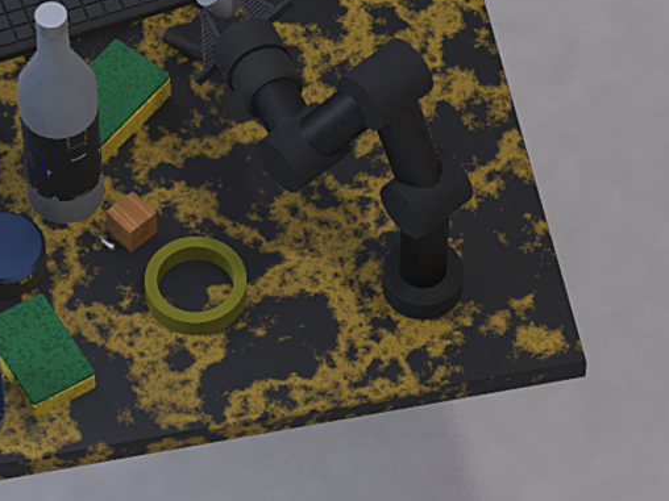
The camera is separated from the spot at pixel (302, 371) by 14 ft.
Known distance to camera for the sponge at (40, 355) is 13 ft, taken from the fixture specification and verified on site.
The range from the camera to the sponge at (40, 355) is 13 ft.
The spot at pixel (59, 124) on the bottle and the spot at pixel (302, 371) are 1 ft apart.
